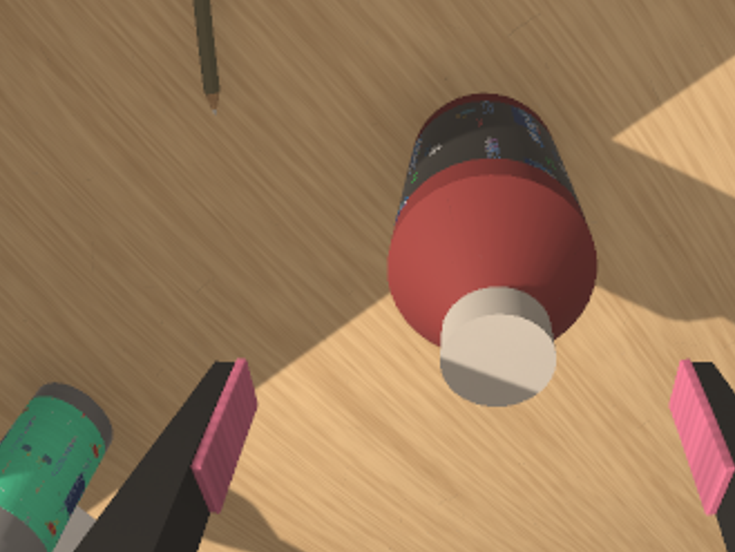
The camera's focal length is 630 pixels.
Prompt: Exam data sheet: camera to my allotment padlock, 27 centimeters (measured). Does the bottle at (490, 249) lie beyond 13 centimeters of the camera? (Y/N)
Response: Y.

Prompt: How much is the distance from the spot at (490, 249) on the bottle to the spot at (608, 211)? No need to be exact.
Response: That's roughly 15 centimeters.

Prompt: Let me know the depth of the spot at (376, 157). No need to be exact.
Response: Estimated at 29 centimeters.

